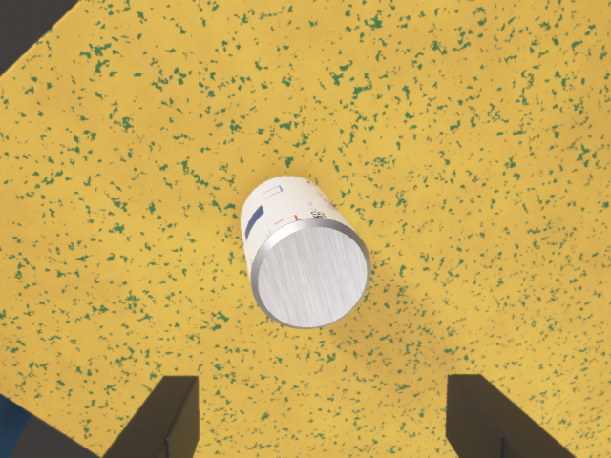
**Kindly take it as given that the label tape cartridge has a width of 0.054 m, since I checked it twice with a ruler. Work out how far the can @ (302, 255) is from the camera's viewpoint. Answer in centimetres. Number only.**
26.3

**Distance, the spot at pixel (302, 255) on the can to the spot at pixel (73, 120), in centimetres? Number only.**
19.1

